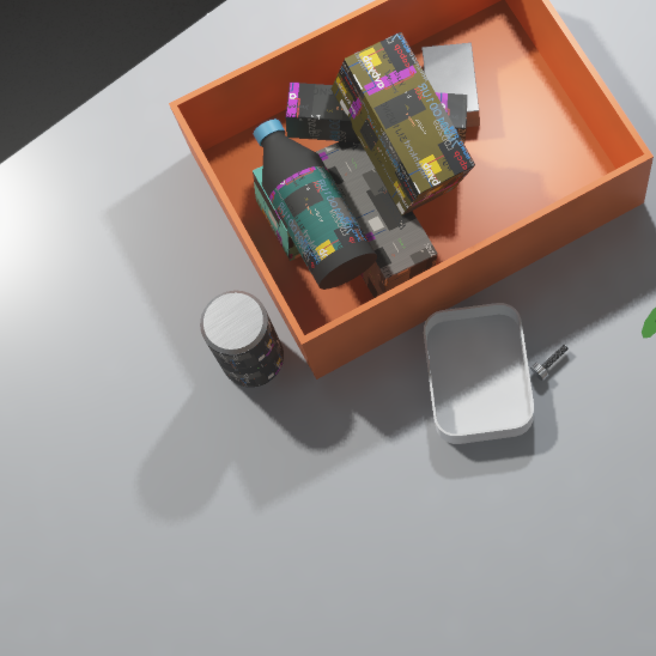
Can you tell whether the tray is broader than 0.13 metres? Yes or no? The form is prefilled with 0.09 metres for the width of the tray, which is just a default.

no

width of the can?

approximately 0.06 metres

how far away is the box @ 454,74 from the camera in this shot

approximately 1.68 metres

